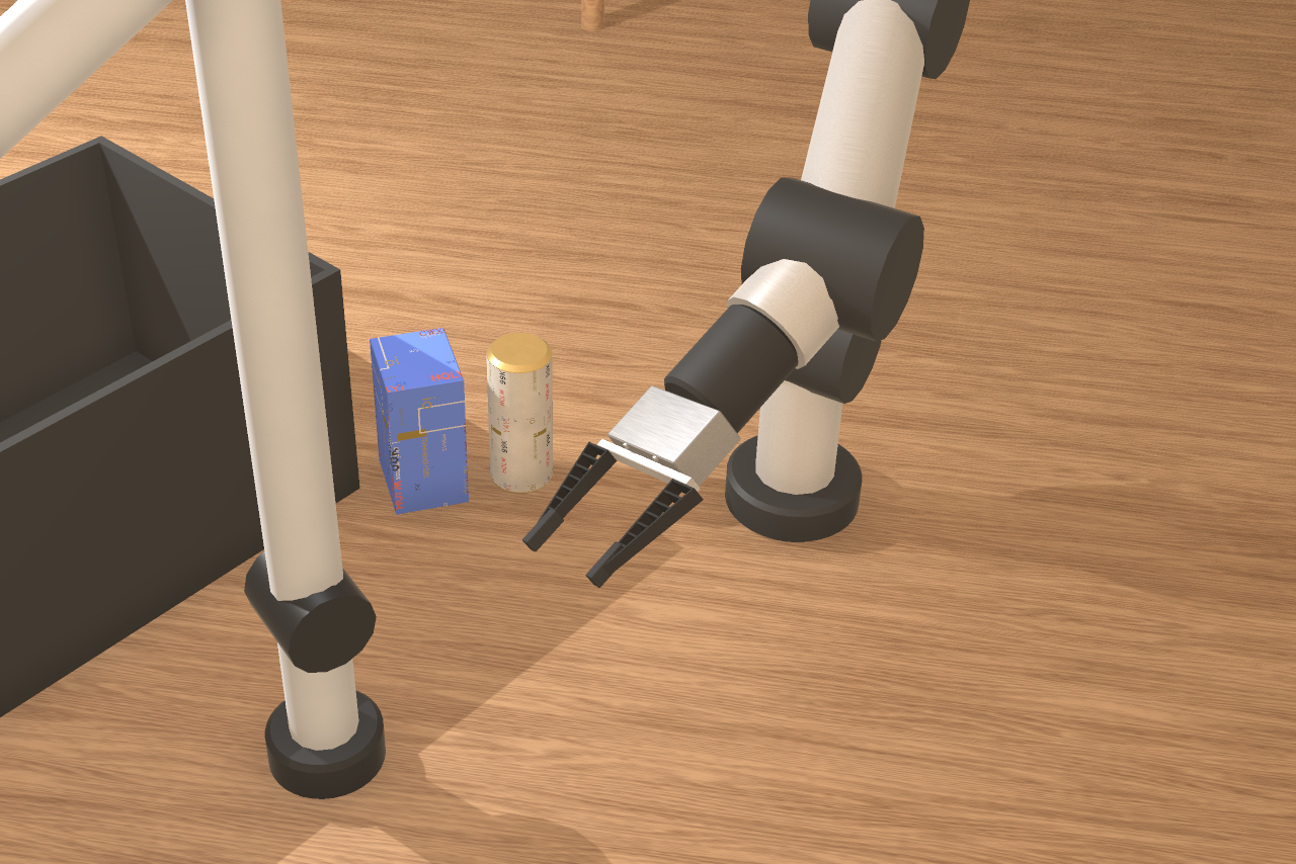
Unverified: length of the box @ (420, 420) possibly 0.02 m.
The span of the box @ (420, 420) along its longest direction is 0.15 m.
